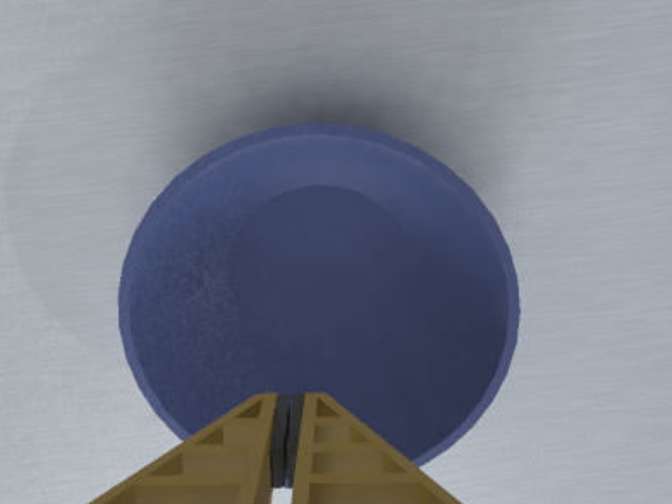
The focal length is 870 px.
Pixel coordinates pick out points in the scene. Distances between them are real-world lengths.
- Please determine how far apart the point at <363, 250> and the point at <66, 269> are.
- 9 centimetres
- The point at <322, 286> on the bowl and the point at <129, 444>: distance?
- 9 centimetres
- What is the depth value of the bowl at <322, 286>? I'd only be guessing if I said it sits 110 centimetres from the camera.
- 26 centimetres
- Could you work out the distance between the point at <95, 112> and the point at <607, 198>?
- 15 centimetres
